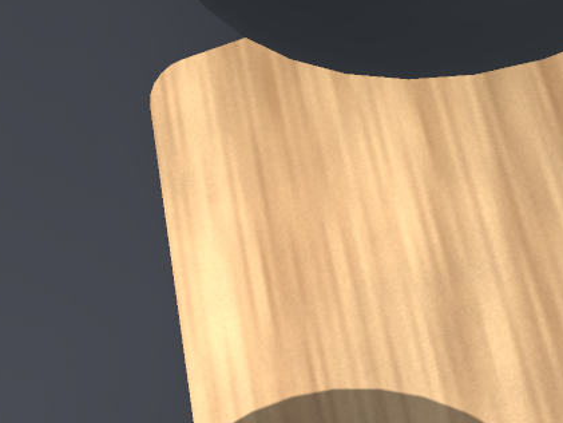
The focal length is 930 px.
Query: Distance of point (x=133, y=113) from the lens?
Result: 26cm
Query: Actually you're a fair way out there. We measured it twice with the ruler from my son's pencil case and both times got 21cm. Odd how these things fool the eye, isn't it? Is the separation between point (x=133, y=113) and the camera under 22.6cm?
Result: yep
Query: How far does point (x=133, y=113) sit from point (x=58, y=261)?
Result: 3.7cm
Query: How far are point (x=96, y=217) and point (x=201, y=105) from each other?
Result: 3.3cm
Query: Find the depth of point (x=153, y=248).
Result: 19.6cm
